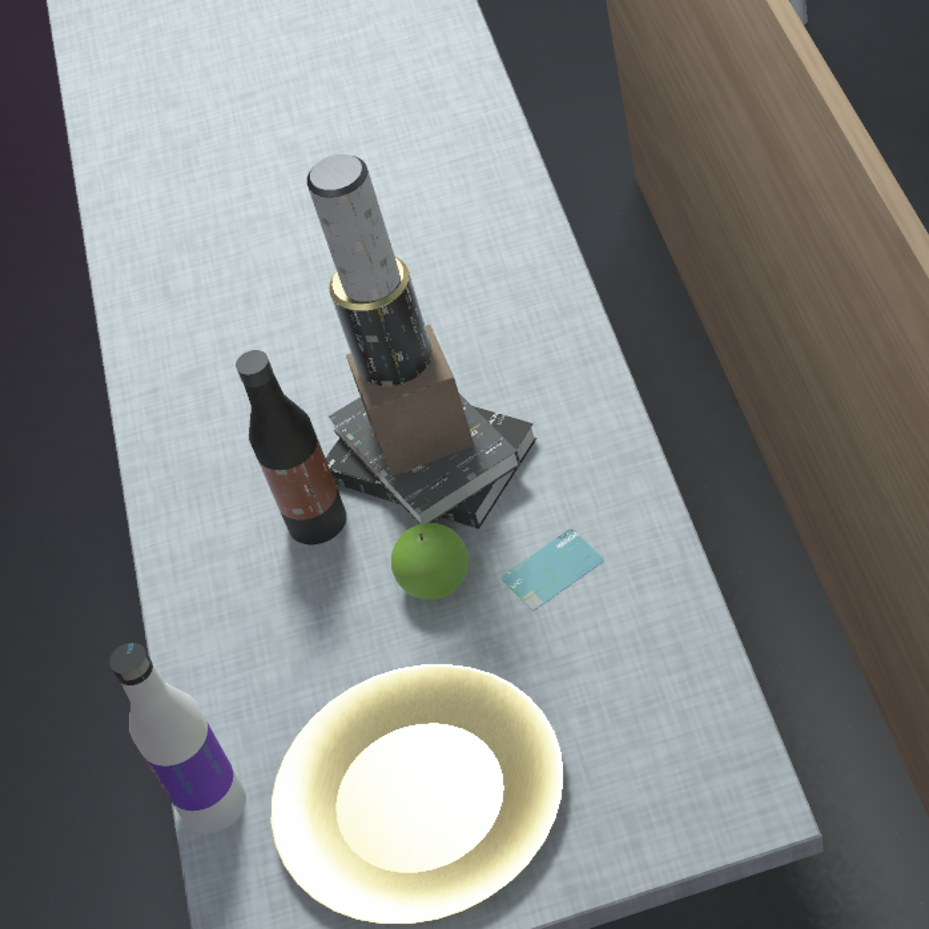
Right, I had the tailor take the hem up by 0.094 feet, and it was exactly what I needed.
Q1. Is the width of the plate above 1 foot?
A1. Nope.

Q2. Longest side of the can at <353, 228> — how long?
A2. About 0.5 feet.

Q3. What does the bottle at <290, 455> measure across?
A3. About 0.2 feet.

